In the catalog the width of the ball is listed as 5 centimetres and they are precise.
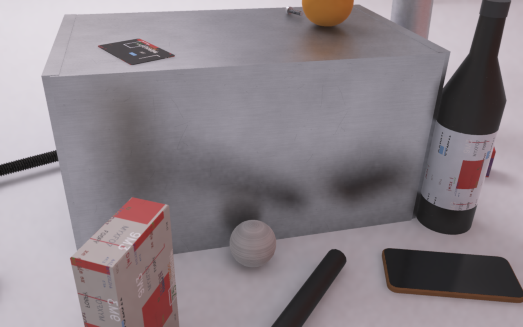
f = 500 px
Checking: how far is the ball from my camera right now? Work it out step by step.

True size: about 5.0 cm (your figure)
Edges: (229, 243), (276, 243)
Size in pixels = 276 - 229 = 47 px
Depth = focal length * true size / size in pixels = 500 * 5.0 / 47 = 53.2 cm
